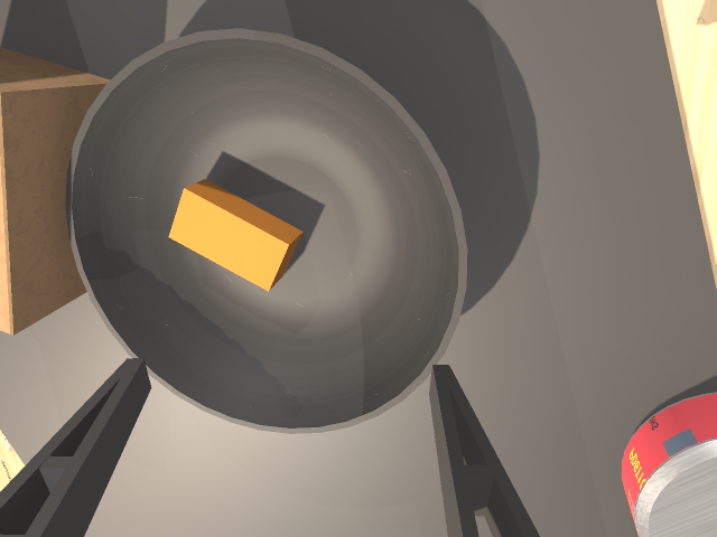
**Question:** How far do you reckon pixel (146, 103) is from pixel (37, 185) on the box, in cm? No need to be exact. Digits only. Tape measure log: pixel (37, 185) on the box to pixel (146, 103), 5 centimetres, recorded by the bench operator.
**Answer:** 5

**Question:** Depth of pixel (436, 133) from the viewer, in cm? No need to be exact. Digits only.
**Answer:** 20

